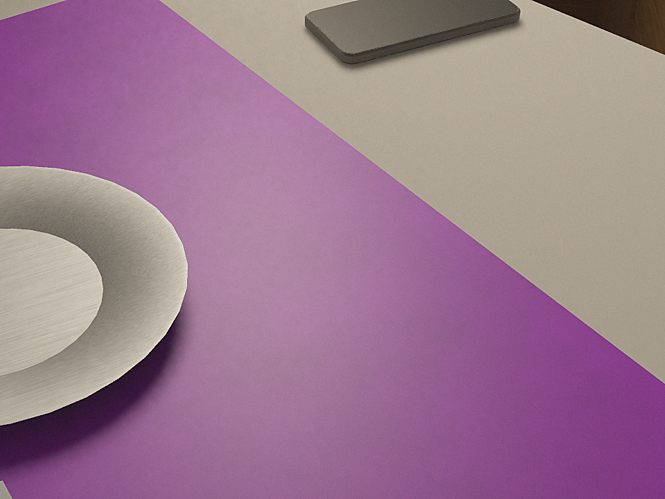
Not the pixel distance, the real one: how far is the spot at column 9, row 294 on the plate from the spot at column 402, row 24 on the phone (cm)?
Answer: 36.3
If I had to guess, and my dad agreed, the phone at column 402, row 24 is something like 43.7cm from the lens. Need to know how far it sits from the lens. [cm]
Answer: 90
